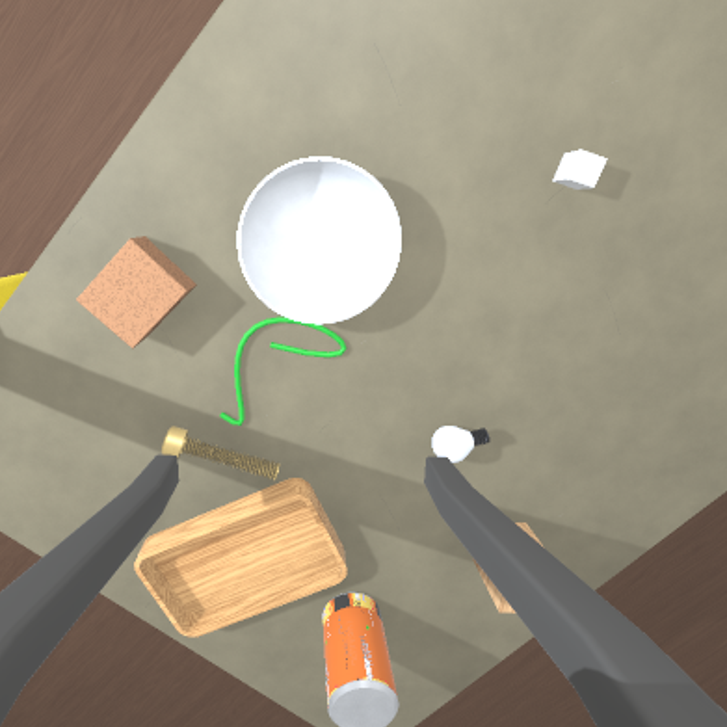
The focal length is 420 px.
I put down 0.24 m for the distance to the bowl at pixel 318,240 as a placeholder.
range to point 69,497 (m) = 0.45
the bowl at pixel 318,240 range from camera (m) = 0.39
